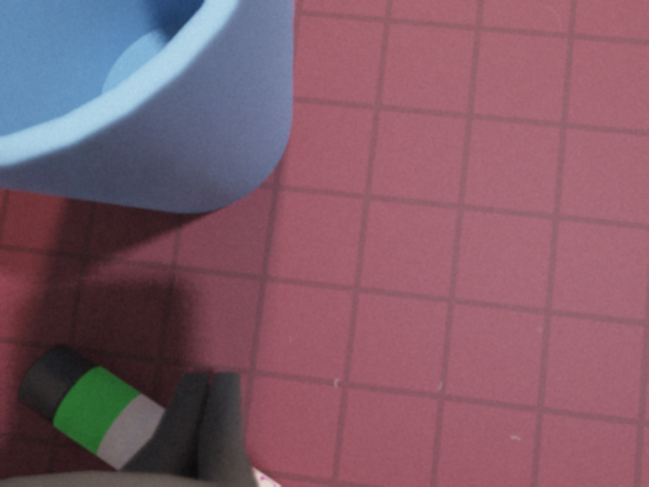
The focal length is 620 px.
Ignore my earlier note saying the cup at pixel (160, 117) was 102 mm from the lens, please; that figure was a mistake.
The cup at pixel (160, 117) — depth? The range from the camera to the cup at pixel (160, 117) is 74 mm.
